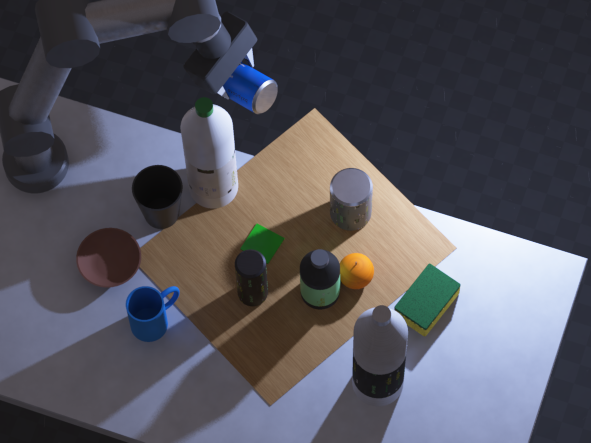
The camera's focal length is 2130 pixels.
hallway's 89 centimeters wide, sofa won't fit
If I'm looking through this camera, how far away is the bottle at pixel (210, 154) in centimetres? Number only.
359
